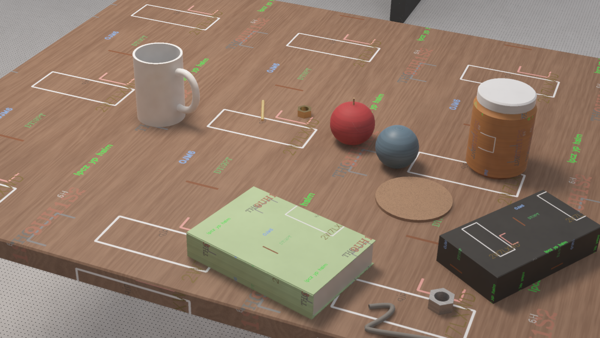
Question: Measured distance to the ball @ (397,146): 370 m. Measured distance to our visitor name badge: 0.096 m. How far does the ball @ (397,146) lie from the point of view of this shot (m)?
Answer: I think there's been a mix-up: it looks like 1.207 m, not 370 m.

